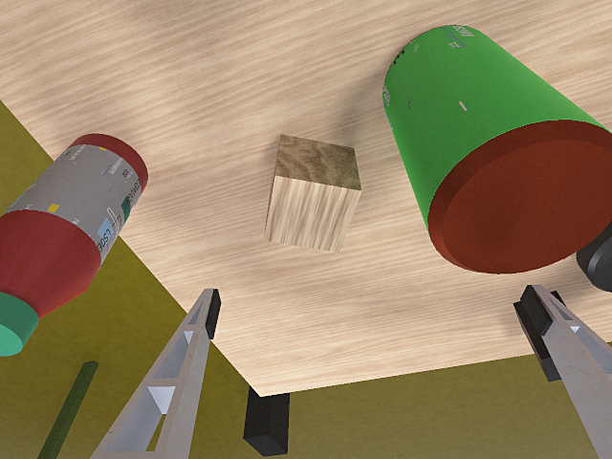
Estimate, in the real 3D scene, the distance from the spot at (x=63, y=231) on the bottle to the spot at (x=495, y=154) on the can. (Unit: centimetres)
18.9 cm
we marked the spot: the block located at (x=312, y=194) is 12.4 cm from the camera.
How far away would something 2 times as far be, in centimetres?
24.8 cm
